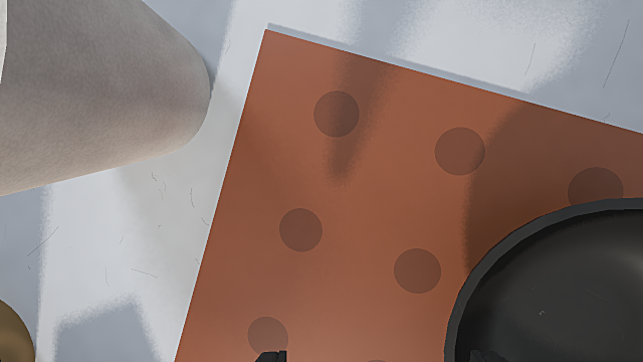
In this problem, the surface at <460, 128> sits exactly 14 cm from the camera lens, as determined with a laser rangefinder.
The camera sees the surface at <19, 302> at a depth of 18 cm.
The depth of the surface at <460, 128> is 14 cm.
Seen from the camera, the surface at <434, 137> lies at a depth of 14 cm.
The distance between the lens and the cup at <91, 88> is 9 cm.
